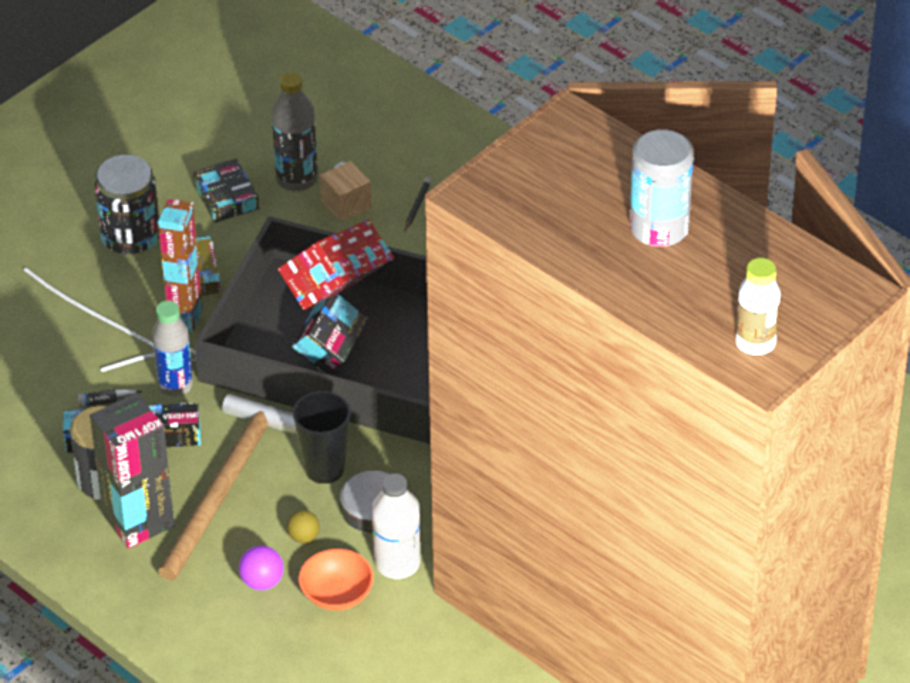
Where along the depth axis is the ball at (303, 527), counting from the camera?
About 14.1 ft
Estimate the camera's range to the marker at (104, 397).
About 14.7 ft
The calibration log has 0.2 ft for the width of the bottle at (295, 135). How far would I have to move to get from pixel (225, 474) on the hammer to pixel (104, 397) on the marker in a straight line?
About 0.8 ft
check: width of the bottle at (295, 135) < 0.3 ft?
Yes
